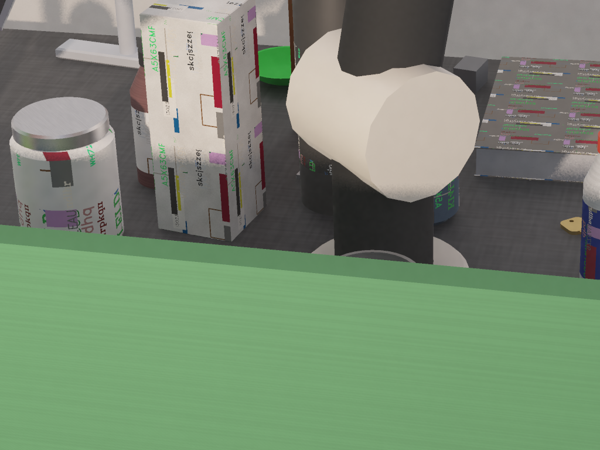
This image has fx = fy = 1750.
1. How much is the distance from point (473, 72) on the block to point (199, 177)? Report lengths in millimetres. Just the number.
380
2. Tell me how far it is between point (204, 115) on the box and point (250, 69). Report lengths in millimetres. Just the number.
60
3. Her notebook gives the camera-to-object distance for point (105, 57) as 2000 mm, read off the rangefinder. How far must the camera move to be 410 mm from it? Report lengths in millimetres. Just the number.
1590
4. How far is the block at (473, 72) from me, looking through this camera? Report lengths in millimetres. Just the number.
1885
